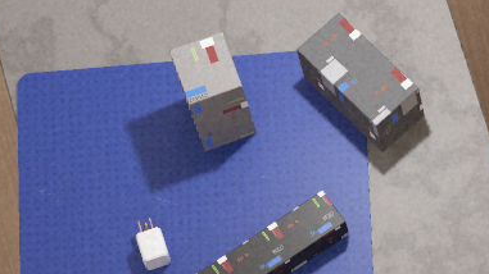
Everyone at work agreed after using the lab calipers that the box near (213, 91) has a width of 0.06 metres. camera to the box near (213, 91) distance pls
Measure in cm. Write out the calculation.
Physical size = 6.0 cm (your figure)
Opposite edges: (186, 101), (239, 82)
Size in pixels = √((239 - 186)² + (101 - 82)²) = 56 px
Focal length ≈ 4280 px
Depth = focal length · physical size / size in pixels = 4280 · 6.0 / 56 = 458.6 cm
